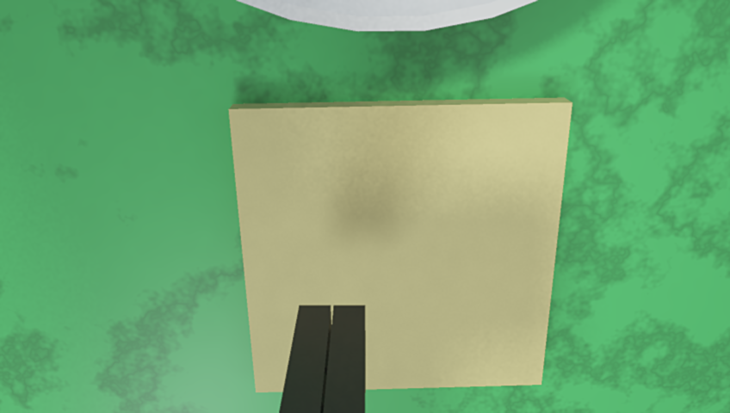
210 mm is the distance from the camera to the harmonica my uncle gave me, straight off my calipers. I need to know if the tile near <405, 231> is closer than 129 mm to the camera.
no
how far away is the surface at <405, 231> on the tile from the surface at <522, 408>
~86 mm
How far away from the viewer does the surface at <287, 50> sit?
Somewhere near 176 mm.
